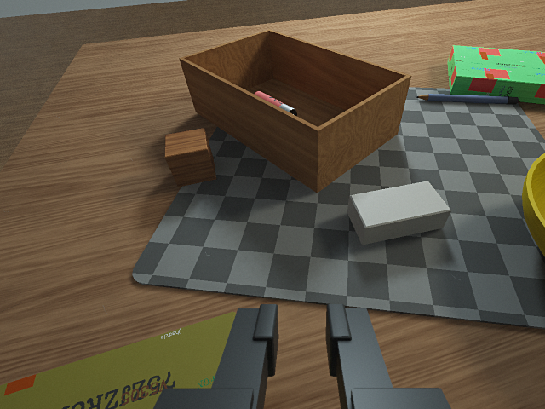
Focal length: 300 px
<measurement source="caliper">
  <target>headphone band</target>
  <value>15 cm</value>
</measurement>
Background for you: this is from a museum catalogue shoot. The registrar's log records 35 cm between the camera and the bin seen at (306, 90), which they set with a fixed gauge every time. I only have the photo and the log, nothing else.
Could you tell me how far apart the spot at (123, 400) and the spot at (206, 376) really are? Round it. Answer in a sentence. I get 4 cm.
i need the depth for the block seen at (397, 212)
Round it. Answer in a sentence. That's 19 cm.
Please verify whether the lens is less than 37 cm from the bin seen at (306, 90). yes
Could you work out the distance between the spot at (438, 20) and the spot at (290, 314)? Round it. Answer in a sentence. It comes to 60 cm.
